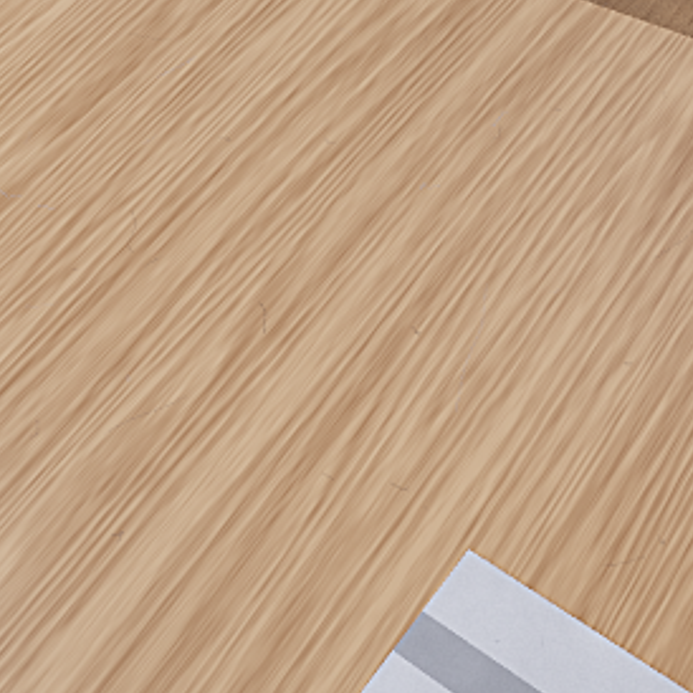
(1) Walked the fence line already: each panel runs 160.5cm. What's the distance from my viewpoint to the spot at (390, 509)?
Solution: ~30.5cm
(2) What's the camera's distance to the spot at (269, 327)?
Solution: ~35cm
